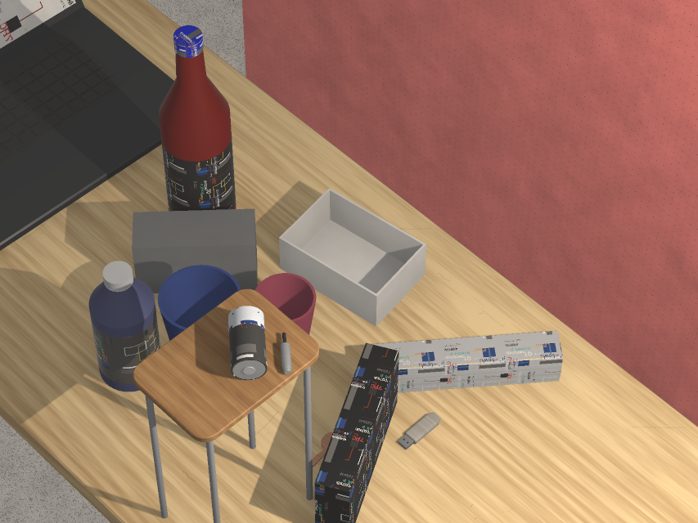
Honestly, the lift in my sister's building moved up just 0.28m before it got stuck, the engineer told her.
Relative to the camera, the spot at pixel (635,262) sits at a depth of 2.46m.
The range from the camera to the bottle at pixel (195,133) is 2.07m.
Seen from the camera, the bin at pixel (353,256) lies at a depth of 2.21m.
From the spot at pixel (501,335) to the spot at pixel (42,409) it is 0.49m.
